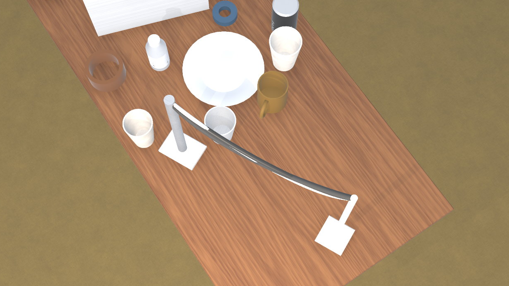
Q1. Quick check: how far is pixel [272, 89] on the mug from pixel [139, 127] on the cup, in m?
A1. 0.35 m

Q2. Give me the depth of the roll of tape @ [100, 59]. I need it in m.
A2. 1.9 m

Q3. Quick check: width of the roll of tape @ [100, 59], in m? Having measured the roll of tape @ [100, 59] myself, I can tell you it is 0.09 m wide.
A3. 0.09 m

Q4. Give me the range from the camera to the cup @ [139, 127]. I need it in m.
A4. 1.76 m

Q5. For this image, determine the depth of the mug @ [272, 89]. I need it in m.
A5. 1.8 m

